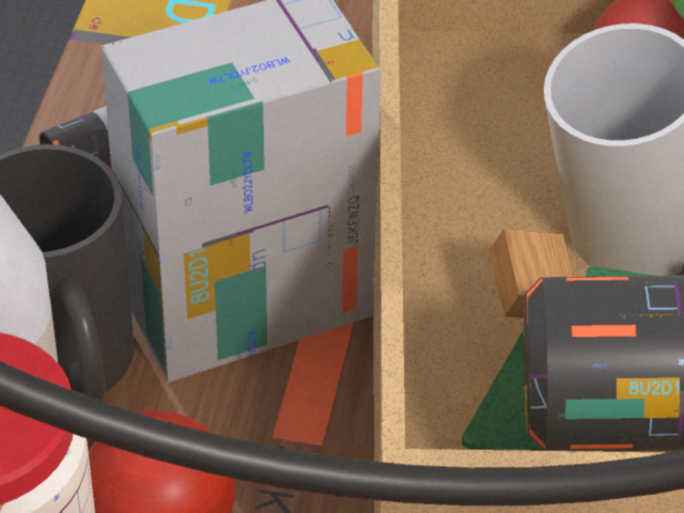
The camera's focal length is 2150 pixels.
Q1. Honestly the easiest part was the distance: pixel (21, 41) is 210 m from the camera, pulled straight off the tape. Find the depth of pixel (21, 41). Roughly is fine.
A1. It looks closer to 214 cm, so I'd double-check that 210 m.

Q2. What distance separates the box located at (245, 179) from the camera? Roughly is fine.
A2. 92 cm

